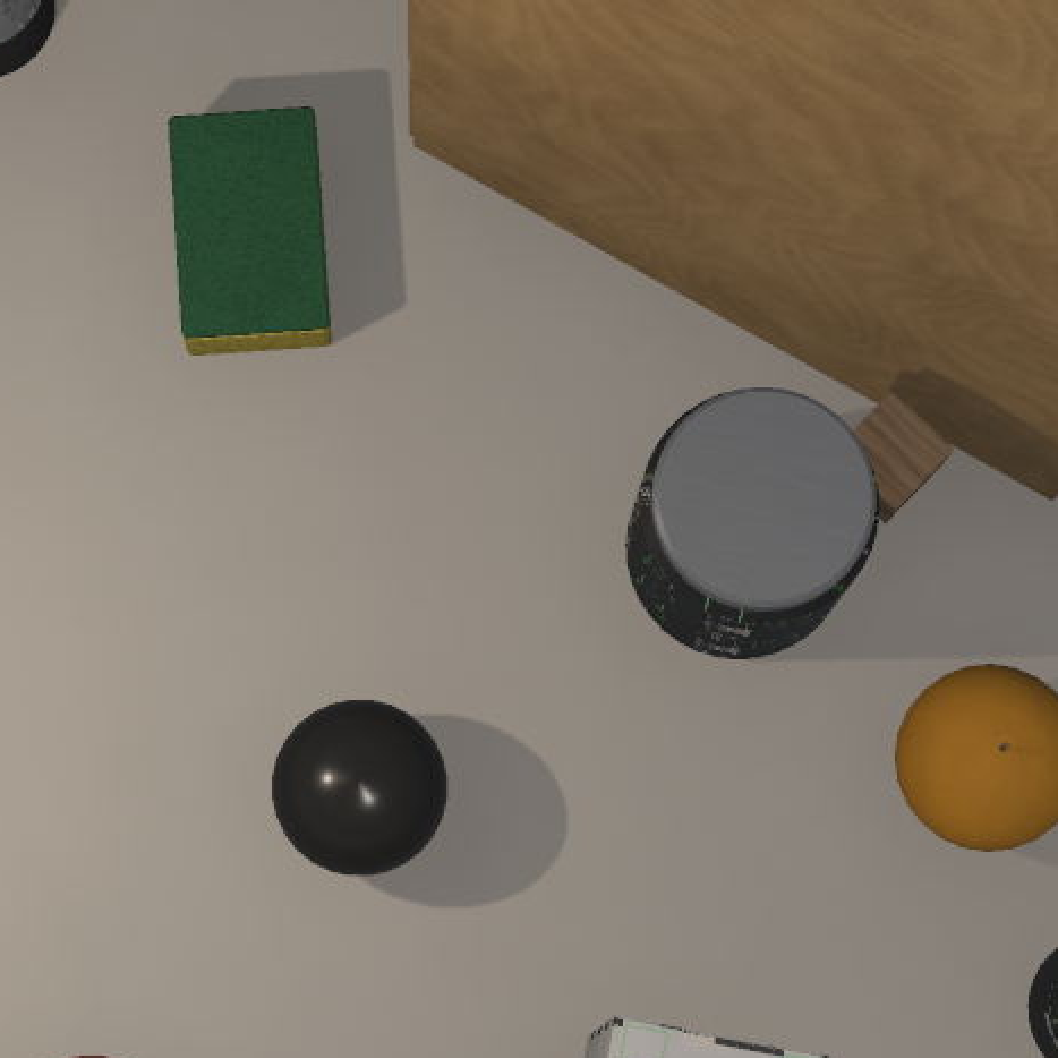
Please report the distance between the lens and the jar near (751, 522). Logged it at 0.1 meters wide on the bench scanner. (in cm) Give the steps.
Real span = 10.0 cm (given)
Edges: (654, 451), (843, 592)
Span in pixels = √((843 − 654)² + (592 − 451)²) = 236 px
Focal length ≈ 3720 px
Distance from the camera = focal length × real span / span in pixels = 3720 × 10.0 / 236 = 157.6 cm
